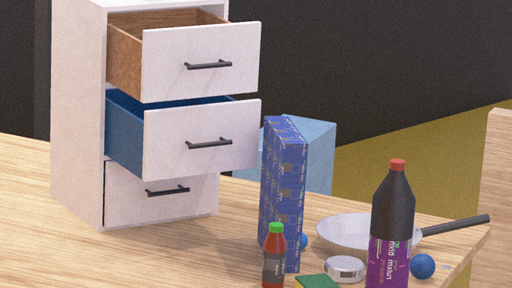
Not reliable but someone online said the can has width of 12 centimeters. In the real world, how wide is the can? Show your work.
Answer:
Depth ≈ 342.4 cm
Opposite edges: (324, 269), (363, 269)
Apparent span = 363 - 324 = 39 px
Focal length ≈ 1610 px
Real span = depth · apparent span / focal length = 342.4 · 39 / 1610 = 8.3 cm
